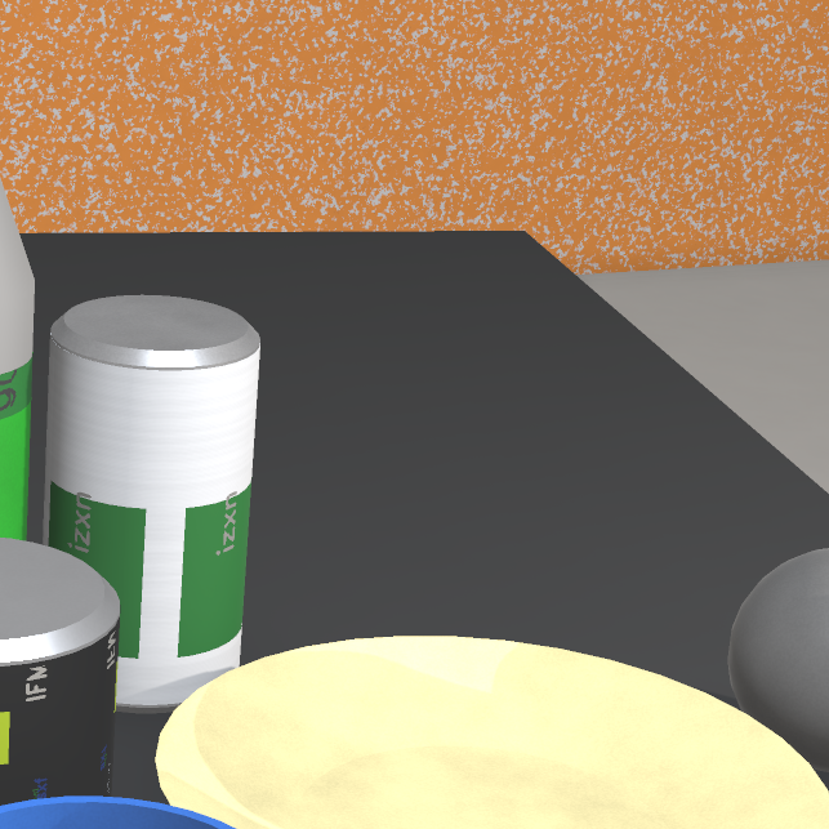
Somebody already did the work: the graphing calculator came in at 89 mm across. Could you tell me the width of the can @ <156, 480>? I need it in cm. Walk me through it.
Depth ≈ 82.5 cm
Edges: (44, 500), (249, 507)
Apparent size = √((249 − 44)² + (507 − 500)²) = 205 px
Focal length ≈ 2620 px
Real size = depth × apparent size ÷ focal length = 82.5 × 205 ÷ 2620 = 6.5 cm
